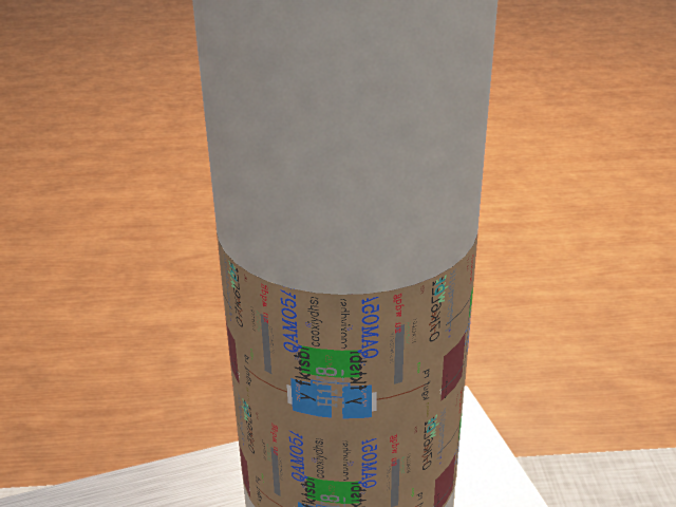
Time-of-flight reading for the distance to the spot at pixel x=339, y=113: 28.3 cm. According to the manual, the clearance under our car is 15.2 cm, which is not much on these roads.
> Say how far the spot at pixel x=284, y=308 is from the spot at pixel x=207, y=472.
21.1 cm
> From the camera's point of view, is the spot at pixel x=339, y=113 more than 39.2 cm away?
no
